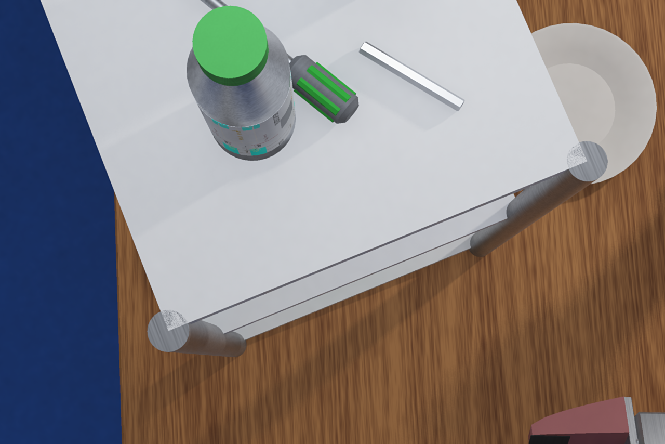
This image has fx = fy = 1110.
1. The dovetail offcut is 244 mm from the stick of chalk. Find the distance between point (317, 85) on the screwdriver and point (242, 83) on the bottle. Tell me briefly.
I'd say 118 mm.
